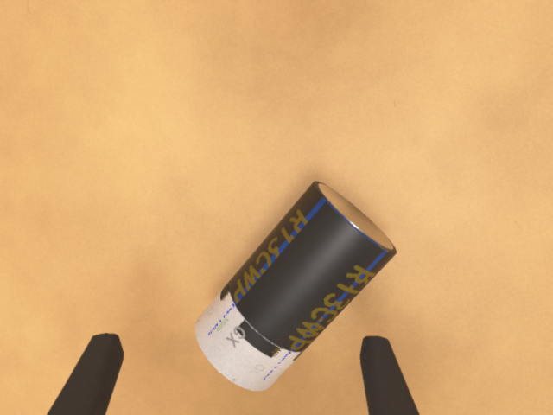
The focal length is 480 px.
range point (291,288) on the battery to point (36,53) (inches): 5
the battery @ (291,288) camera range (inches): 5
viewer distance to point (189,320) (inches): 7
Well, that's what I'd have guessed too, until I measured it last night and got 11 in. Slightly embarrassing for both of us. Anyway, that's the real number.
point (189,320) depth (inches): 11
